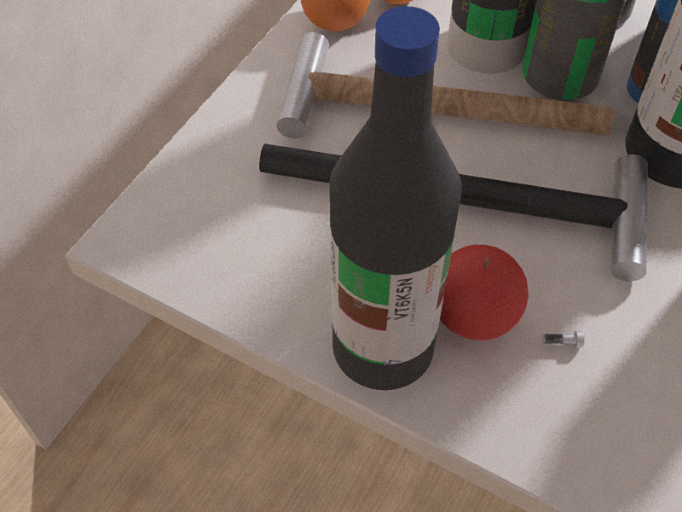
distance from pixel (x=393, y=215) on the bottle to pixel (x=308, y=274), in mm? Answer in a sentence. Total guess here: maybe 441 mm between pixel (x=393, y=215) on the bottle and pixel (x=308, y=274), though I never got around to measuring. I get 227 mm.
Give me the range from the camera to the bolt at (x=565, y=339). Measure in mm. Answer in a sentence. I'd say 647 mm.
